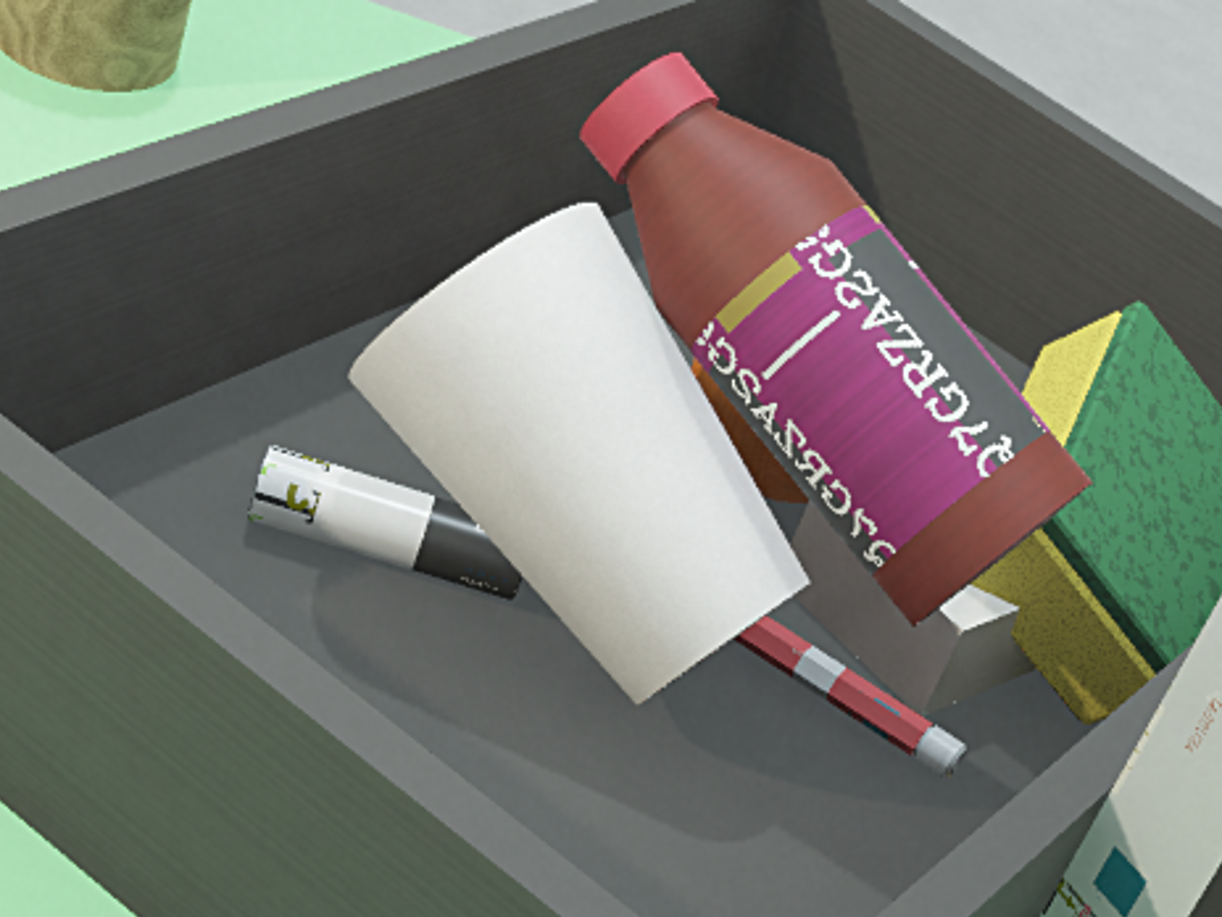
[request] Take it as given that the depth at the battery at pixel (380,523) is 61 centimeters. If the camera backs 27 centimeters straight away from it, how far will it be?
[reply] 88 centimeters
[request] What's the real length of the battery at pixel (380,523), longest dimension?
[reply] 5.8 centimeters
